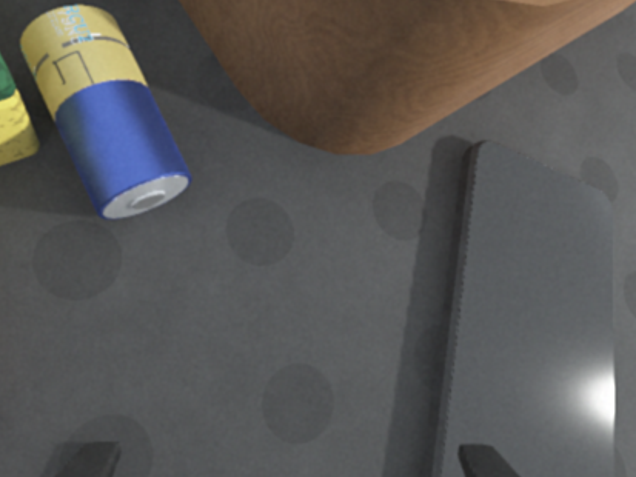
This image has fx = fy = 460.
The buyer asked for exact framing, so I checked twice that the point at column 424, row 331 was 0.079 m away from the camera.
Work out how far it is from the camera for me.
0.079 m.
